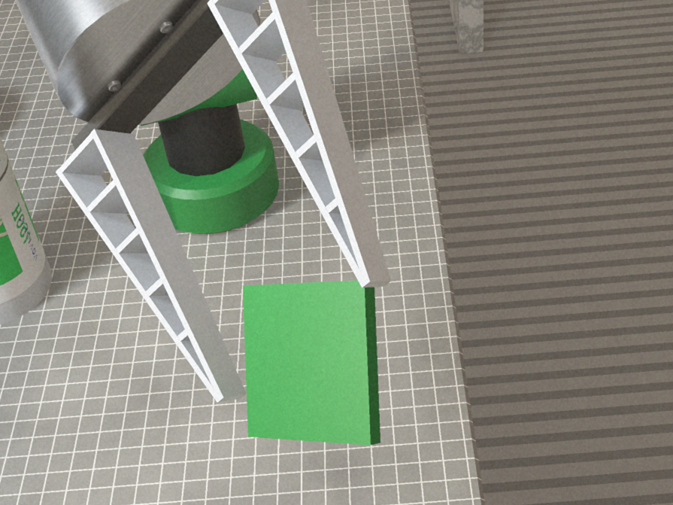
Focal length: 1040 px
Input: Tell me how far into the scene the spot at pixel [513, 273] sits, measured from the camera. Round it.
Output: 68 inches.
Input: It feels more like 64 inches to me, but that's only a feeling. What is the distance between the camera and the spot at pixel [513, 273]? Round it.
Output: 68 inches.
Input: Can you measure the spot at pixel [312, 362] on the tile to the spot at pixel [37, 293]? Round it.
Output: 12 inches.
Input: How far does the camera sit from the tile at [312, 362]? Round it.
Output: 14 inches.
